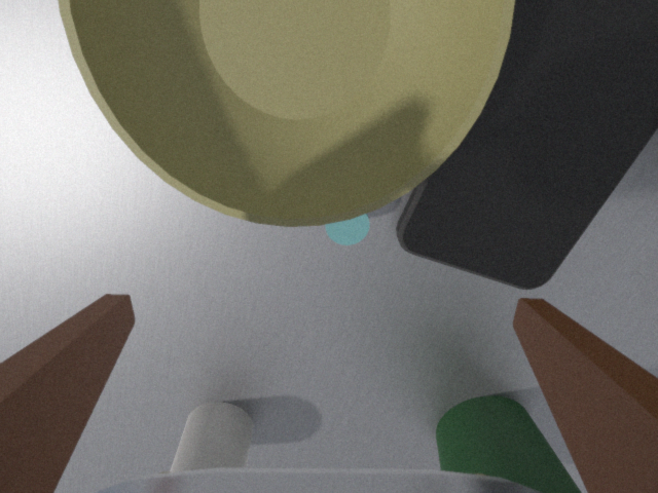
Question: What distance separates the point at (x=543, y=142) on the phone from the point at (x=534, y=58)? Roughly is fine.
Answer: 3 centimetres

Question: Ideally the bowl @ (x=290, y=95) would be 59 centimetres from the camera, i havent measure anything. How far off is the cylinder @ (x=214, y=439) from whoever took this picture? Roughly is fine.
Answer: 22 centimetres

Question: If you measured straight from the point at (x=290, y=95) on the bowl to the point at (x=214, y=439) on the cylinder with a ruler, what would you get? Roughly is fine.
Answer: 17 centimetres

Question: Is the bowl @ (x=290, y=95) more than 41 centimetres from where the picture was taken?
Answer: nope

